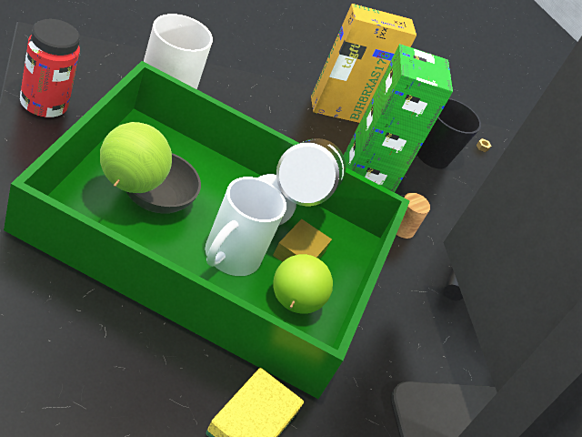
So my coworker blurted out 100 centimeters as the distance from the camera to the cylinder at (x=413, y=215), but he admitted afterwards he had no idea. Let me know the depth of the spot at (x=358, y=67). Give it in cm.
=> About 126.9 centimeters.
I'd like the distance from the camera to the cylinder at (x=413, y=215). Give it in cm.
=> About 115.9 centimeters.
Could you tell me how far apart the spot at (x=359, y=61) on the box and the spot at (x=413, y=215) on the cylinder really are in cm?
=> About 25.5 centimeters.
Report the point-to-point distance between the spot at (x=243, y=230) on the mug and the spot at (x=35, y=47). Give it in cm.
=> About 34.5 centimeters.
